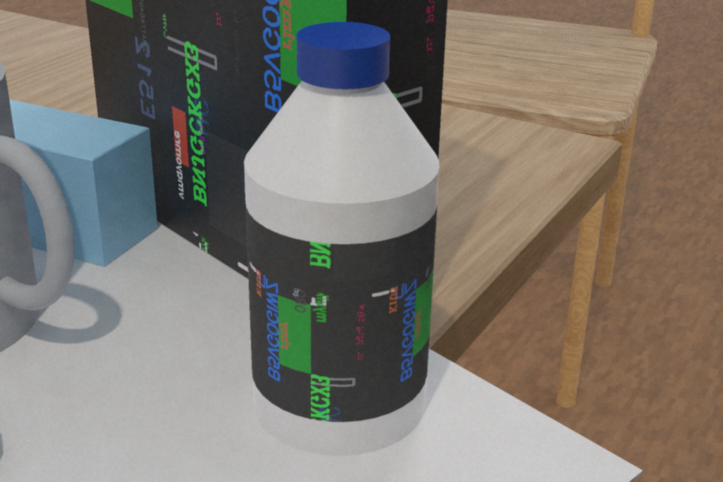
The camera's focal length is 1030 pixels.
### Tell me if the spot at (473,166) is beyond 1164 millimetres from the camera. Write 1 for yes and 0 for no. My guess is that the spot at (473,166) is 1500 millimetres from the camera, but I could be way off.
0

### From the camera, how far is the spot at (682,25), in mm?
The camera is 3339 millimetres from the spot at (682,25).

